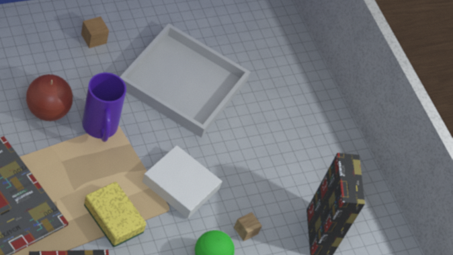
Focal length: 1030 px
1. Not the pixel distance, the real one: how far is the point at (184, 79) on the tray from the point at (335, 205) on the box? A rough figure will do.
approx. 0.4 m
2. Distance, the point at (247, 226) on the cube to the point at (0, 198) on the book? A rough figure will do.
approx. 0.4 m
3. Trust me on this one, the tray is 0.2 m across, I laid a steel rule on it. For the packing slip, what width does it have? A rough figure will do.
0.2 m
